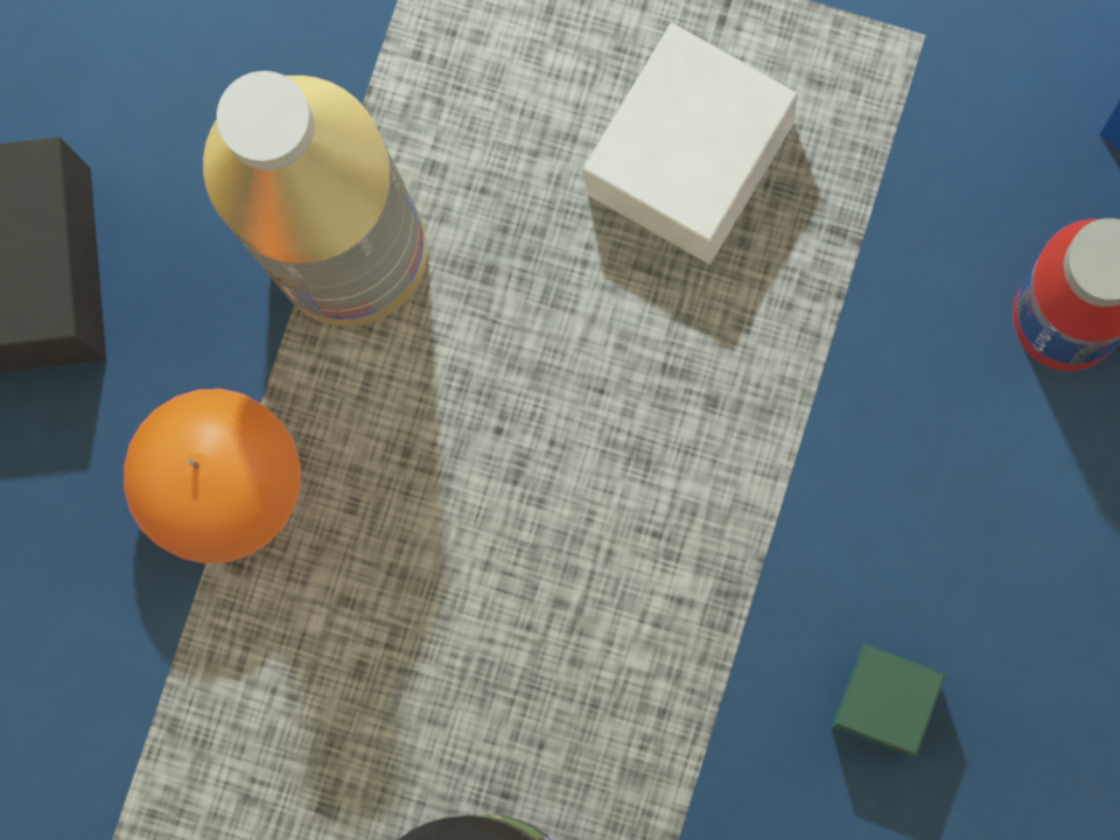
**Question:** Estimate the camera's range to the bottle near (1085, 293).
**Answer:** Somewhere near 0.915 metres.

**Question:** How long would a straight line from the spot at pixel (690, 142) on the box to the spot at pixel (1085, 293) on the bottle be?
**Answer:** Close to 0.172 metres.

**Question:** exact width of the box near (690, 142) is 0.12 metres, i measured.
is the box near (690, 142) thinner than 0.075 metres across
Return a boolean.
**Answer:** false

